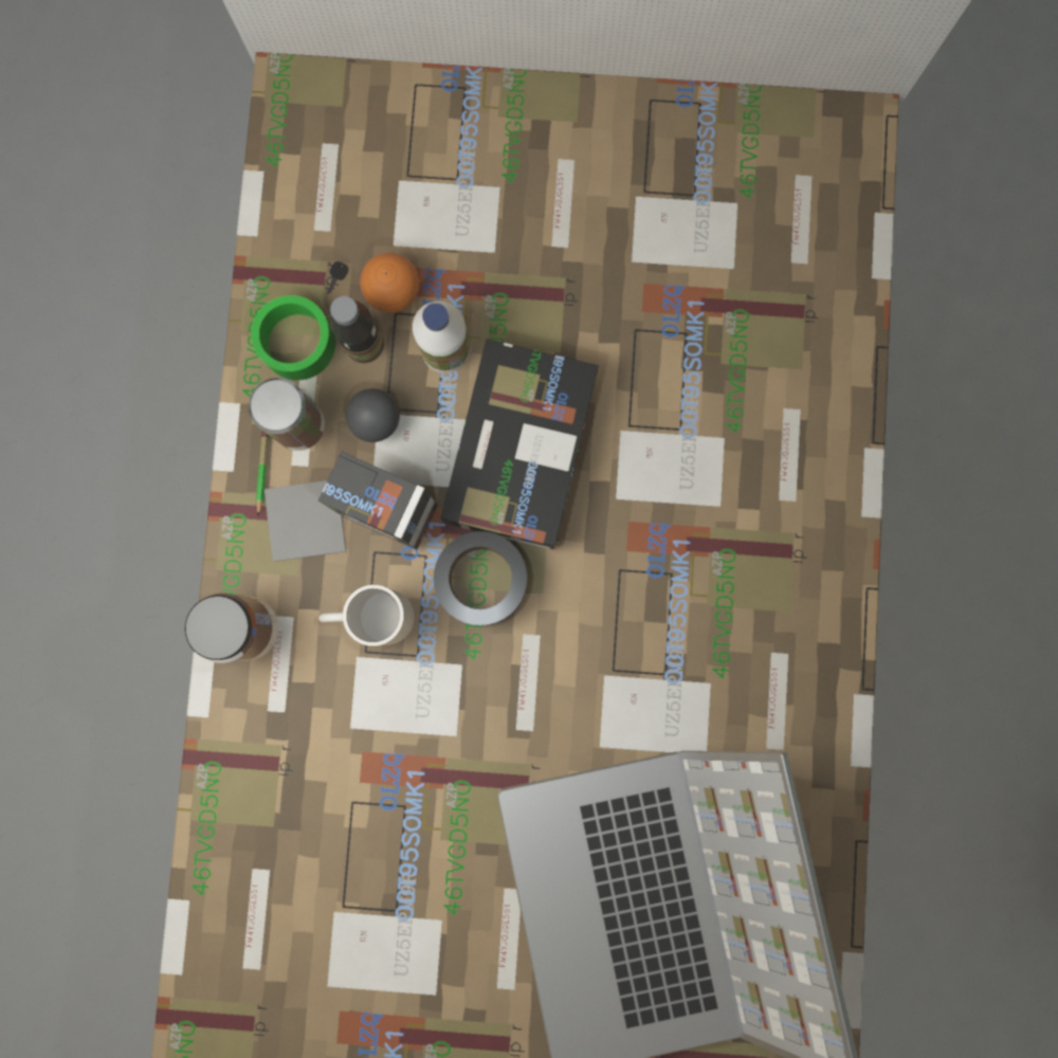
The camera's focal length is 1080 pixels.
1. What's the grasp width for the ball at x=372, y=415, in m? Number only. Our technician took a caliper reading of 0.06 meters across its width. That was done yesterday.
0.06
